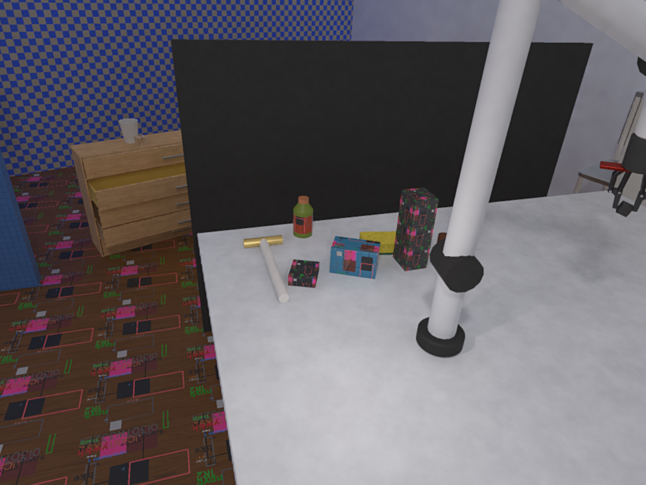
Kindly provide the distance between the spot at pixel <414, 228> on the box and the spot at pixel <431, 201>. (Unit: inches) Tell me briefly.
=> Close to 3.1 inches.
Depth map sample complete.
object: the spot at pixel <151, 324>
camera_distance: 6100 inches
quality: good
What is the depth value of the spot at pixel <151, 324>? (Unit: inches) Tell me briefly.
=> That 6100 inches doesn't fit this picture. I'd estimate 77.9 inches.
